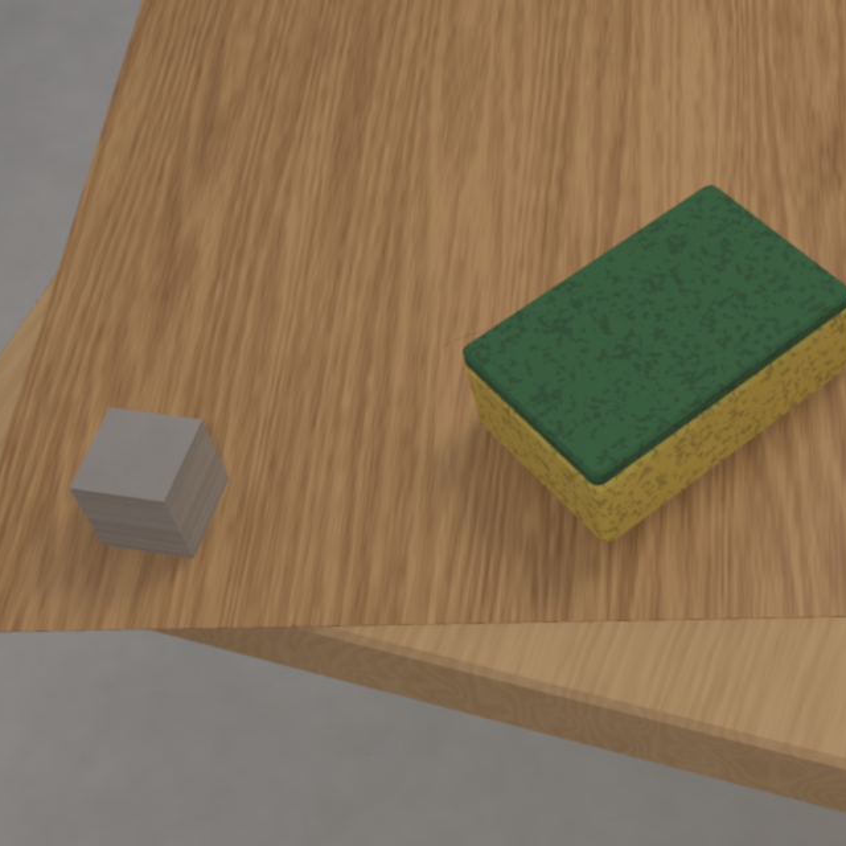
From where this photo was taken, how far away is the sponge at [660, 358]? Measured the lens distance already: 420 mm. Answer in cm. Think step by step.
Depth = 42.0 cm, as given
No estimate is needed, so the answer is 42.0 cm.
